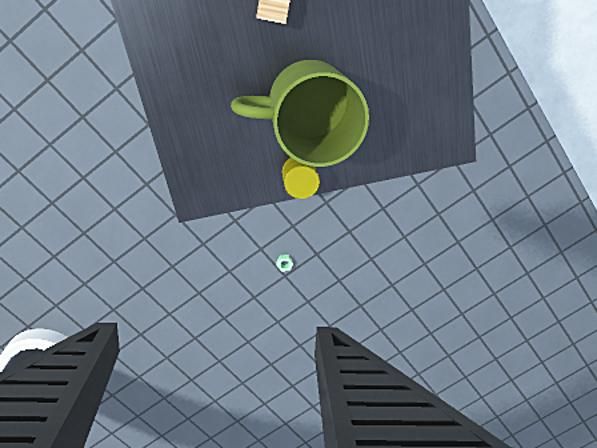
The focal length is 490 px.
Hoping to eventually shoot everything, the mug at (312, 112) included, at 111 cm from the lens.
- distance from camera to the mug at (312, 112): 48 cm.
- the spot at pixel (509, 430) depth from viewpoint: 71 cm.
